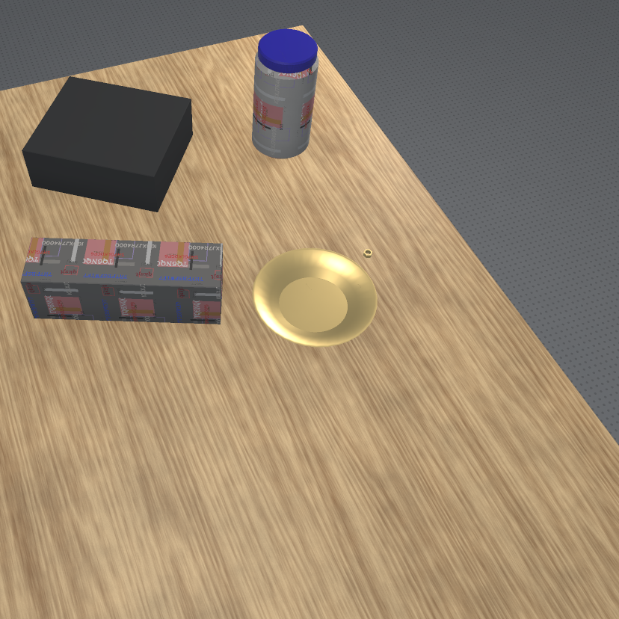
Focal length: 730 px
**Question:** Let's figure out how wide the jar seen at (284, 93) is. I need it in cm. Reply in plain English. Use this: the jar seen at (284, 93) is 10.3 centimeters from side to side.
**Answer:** The width across the jar seen at (284, 93) works out to 10.3 cm.

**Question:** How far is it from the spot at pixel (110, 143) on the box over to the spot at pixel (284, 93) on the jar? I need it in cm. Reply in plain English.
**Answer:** The Euclidean distance from the spot at pixel (110, 143) on the box to the spot at pixel (284, 93) on the jar measures 30.5 cm.

